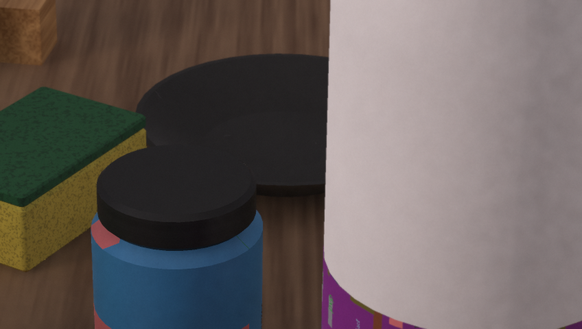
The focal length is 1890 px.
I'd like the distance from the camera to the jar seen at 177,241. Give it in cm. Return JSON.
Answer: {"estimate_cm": 67.8}
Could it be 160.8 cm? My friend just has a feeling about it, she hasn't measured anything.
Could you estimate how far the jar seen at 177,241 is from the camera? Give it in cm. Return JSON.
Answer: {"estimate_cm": 67.8}
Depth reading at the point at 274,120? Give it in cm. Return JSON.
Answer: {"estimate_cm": 96.4}
